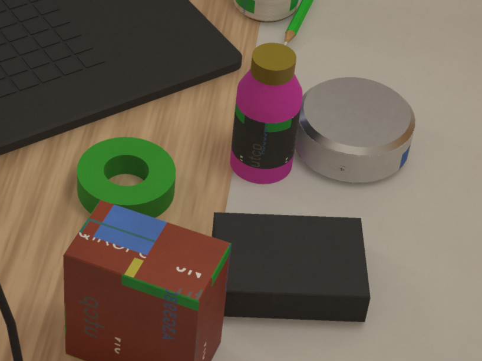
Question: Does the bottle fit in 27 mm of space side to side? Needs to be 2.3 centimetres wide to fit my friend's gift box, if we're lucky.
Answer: no

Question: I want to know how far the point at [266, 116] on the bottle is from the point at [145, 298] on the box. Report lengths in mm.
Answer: 200

